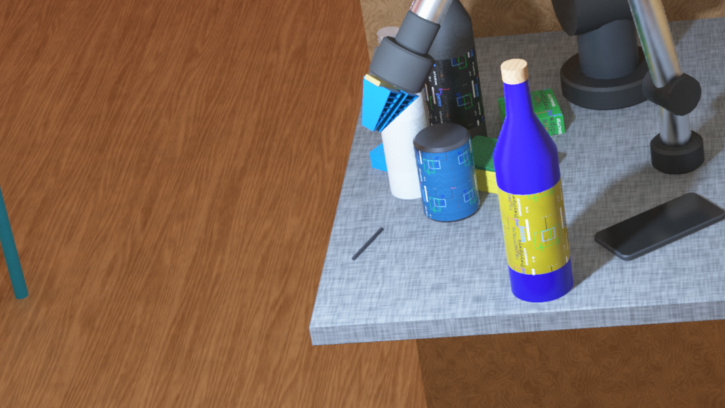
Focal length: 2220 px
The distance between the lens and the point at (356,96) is 5.12 m.
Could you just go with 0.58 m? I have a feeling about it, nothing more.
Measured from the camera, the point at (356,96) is 5.12 m away.
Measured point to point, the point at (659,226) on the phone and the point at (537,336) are 0.84 m apart.
